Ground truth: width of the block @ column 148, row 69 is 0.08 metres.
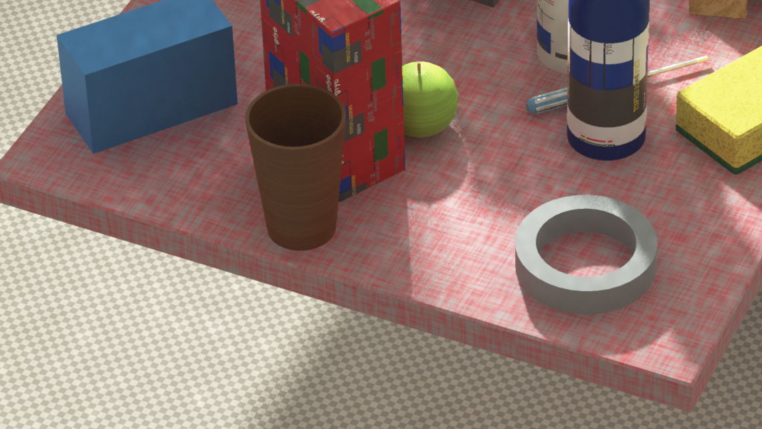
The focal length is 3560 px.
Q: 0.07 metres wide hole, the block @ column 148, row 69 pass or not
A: No.
